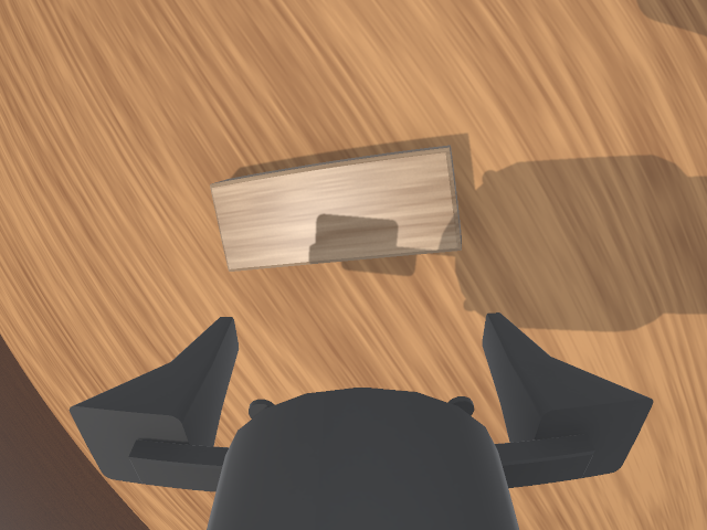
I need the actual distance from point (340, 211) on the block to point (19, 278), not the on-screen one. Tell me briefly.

~8.4 inches

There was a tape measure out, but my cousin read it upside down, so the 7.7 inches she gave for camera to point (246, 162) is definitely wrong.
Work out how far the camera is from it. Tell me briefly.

Roughly 7.1 inches from the viewpoint.

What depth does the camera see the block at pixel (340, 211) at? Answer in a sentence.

That's 6.3 inches.

